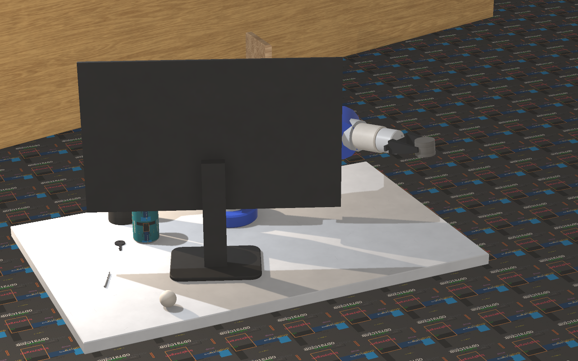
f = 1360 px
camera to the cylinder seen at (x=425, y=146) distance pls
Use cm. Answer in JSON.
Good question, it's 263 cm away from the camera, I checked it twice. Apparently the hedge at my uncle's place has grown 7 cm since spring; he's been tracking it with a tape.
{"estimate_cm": 263}
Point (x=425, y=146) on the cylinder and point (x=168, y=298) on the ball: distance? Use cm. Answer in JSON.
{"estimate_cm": 61}
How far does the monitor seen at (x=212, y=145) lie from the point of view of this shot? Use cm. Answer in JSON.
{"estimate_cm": 244}
